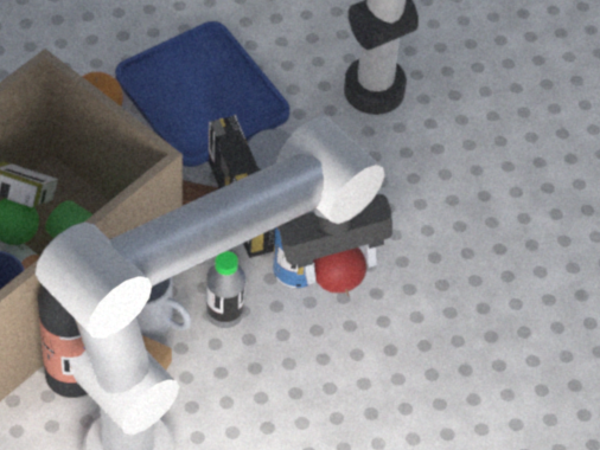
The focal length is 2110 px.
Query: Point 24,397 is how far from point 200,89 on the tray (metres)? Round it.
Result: 0.6 metres
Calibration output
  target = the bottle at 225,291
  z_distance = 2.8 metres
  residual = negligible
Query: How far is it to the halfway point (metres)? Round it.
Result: 1.4 metres
